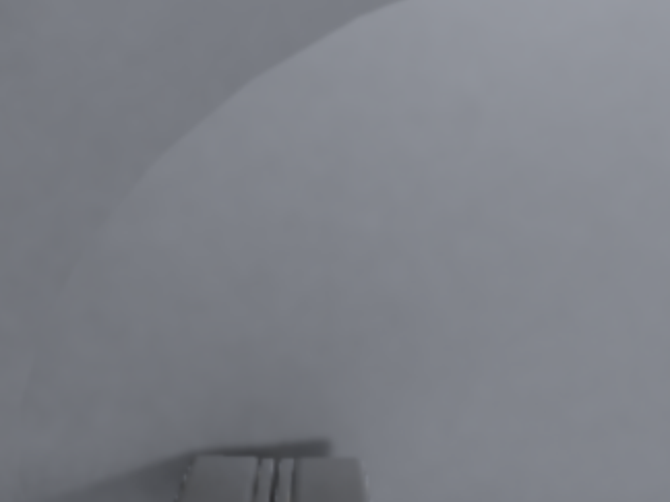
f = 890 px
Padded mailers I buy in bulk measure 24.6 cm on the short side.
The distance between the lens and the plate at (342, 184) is 9.9 cm.
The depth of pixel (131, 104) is 8.6 cm.
